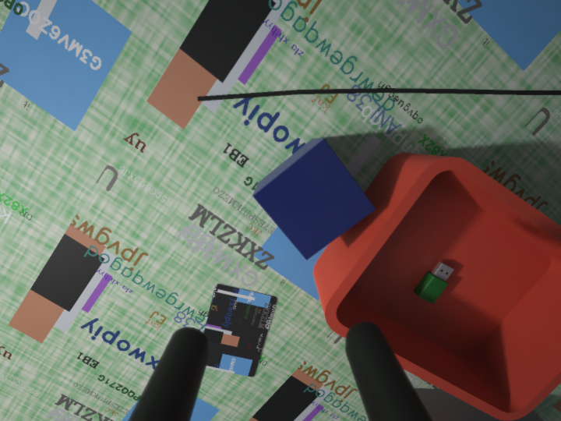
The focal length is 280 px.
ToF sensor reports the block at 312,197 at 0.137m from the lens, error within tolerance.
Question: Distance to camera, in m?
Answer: Based on your figure, 0.137m.

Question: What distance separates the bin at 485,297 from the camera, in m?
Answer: Depth: 0.2m.

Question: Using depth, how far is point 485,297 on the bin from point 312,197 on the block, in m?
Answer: I get 0.162m.

